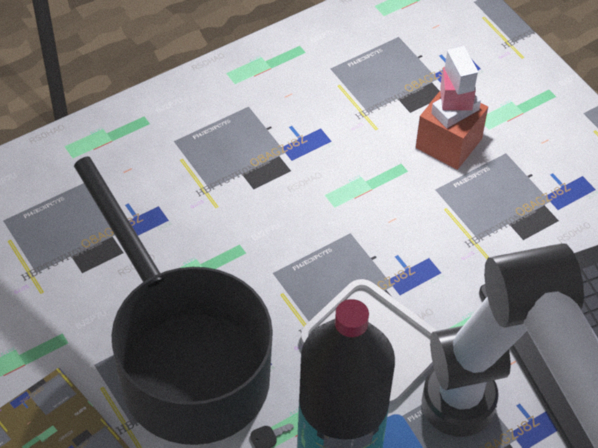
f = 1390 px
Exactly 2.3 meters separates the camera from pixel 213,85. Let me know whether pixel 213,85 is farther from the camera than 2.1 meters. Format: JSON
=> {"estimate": true}
